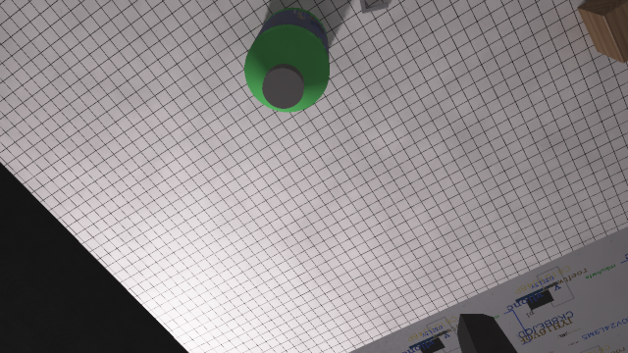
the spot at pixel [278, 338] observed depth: 0.679 metres
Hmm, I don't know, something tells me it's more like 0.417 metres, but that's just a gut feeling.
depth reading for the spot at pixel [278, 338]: 0.679 metres
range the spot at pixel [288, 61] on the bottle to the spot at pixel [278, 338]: 0.43 metres
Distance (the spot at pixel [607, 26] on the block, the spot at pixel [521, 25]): 0.076 metres
